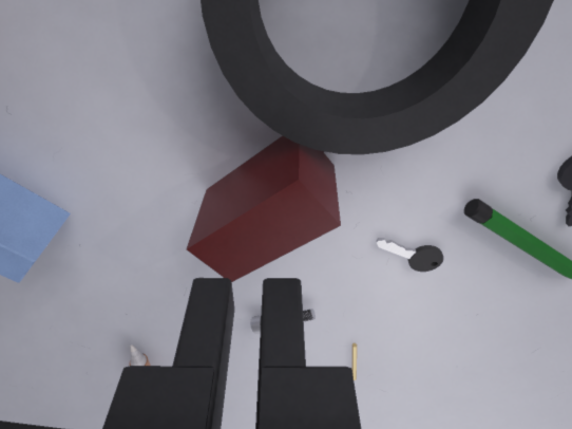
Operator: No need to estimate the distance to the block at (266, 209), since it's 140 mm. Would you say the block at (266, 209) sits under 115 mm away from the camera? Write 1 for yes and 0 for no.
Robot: 0
